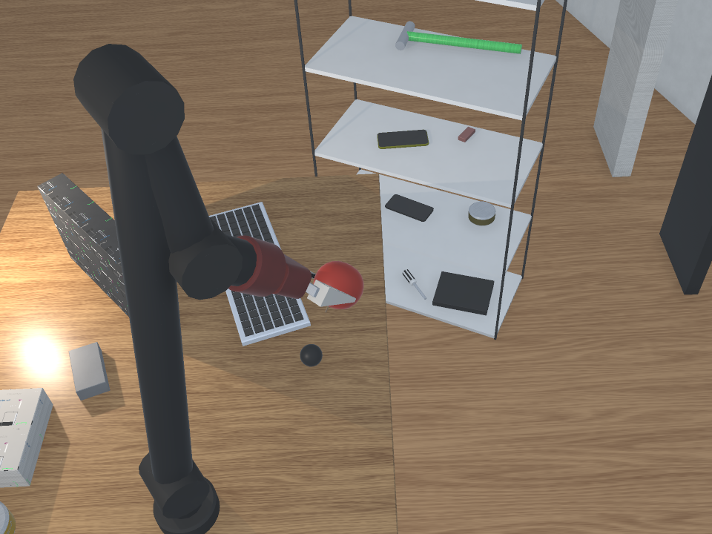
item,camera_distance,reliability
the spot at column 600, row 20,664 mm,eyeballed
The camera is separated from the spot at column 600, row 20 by 3642 mm.
